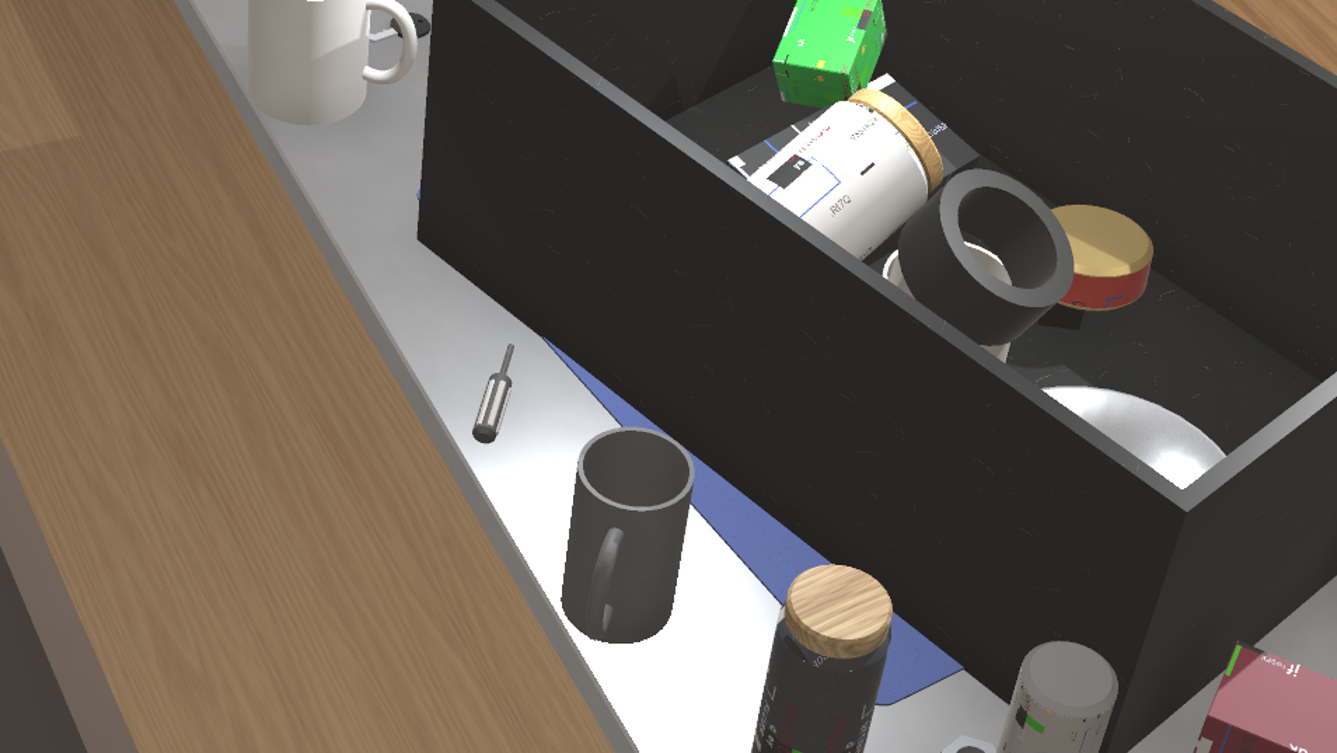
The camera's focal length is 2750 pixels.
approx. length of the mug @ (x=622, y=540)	0.13 metres
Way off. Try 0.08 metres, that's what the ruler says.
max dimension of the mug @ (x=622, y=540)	0.08 metres
